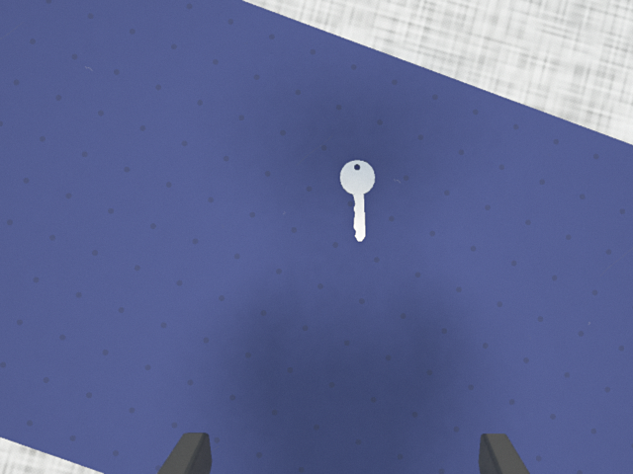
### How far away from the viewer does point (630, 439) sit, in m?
About 0.304 m from the camera.

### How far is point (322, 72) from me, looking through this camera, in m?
That's 0.315 m.

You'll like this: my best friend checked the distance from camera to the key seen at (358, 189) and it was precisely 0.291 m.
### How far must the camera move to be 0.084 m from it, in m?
Going by the figure you gave, it's 0.207 m.

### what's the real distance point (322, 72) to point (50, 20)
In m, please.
I get 0.157 m.

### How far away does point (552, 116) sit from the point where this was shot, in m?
The depth is 0.293 m.

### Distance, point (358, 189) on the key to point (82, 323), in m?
0.172 m

